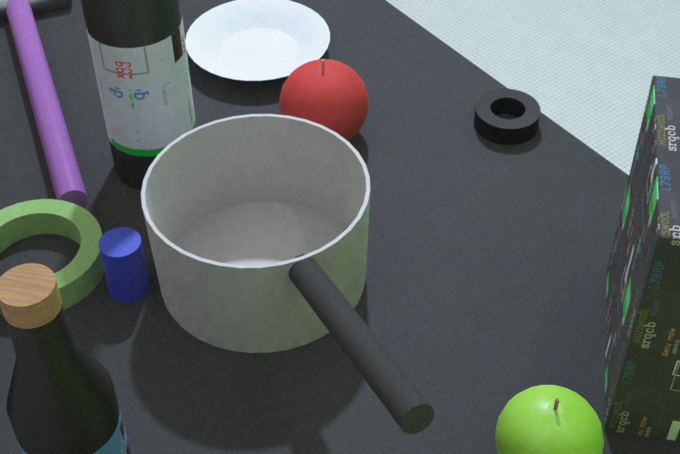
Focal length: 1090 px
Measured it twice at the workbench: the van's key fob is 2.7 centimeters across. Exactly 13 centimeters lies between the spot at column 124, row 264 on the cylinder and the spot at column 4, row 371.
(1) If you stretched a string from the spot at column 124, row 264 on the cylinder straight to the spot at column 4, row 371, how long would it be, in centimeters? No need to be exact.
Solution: The answer is 13 centimeters.
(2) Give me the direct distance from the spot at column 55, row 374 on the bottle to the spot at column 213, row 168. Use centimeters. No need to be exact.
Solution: Straight line: 37 centimeters.
